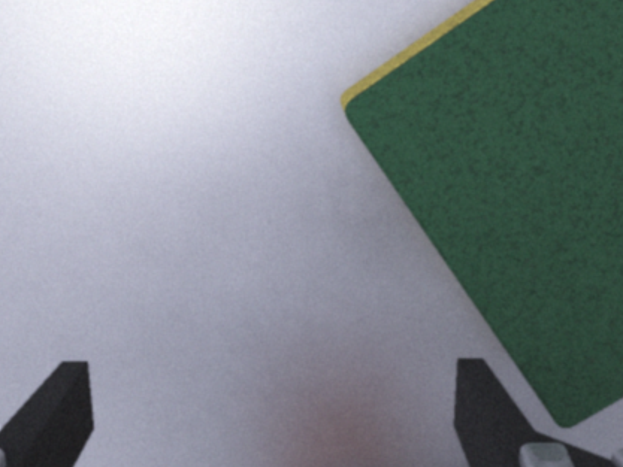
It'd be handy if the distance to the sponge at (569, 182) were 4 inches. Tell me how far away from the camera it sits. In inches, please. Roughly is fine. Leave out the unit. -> 6
